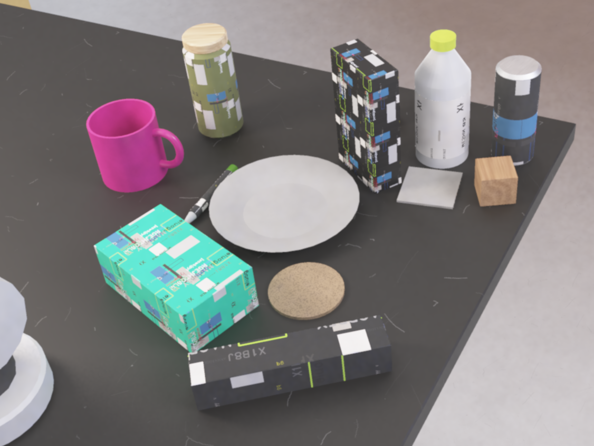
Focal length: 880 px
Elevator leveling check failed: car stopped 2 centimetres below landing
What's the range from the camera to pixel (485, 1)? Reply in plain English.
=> Seen from the camera, pixel (485, 1) lies at a depth of 271 centimetres.
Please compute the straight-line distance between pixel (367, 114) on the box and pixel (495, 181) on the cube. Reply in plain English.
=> A straight line from pixel (367, 114) on the box to pixel (495, 181) on the cube would be 17 centimetres long.
